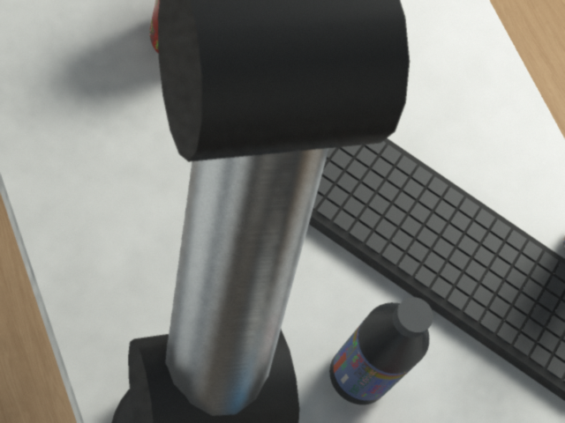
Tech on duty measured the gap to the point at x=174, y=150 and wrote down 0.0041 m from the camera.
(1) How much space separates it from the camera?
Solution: 0.0041 m can't be right. It looks like about 1.075 m.
